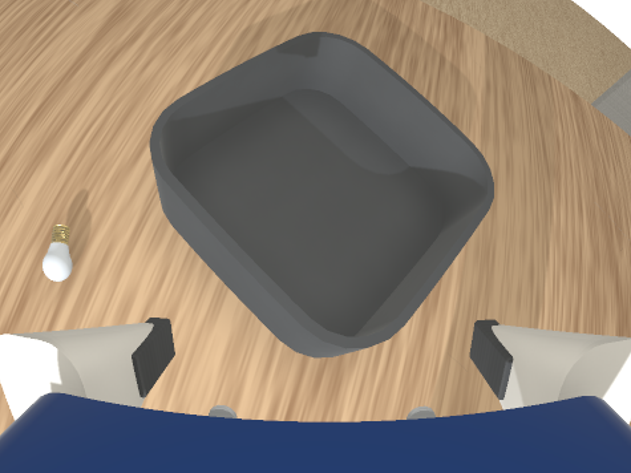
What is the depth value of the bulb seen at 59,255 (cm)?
Close to 23 centimeters.
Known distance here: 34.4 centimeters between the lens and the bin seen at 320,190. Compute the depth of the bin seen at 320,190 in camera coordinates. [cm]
It's 34.4 centimeters, as stated.
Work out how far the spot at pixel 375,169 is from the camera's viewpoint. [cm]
36.8 centimeters.
